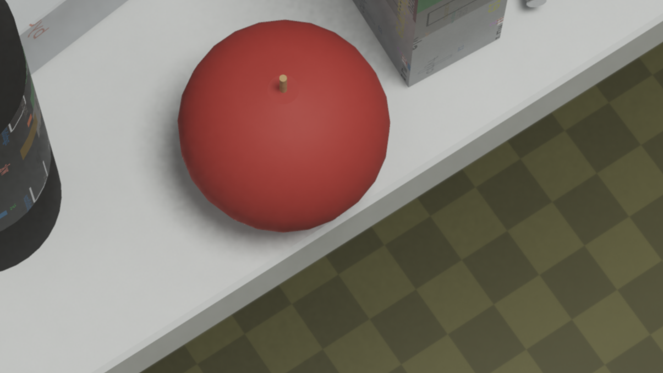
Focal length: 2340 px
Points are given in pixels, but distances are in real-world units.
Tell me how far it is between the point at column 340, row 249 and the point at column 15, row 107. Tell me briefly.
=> Roughly 30in.
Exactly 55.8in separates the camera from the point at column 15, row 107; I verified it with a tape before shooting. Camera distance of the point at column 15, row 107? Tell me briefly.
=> 55.8in.
